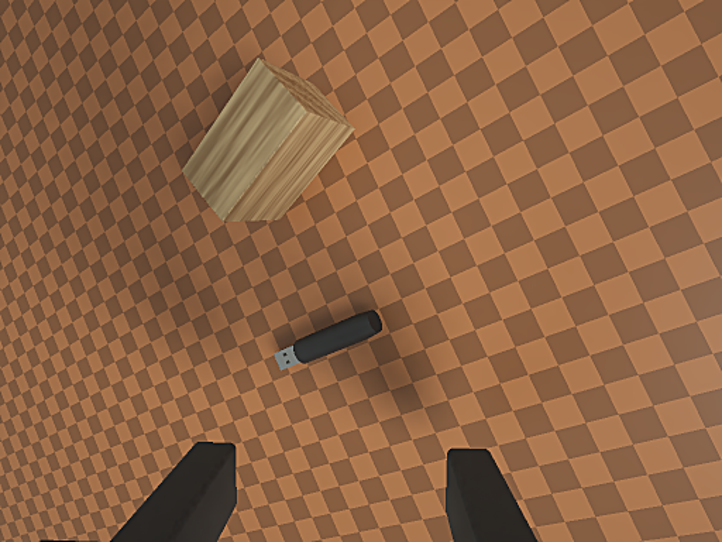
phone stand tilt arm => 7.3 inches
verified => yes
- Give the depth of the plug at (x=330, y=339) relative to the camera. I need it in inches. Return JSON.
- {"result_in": 7.4}
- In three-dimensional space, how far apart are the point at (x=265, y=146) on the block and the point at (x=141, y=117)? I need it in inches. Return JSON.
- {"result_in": 4.4}
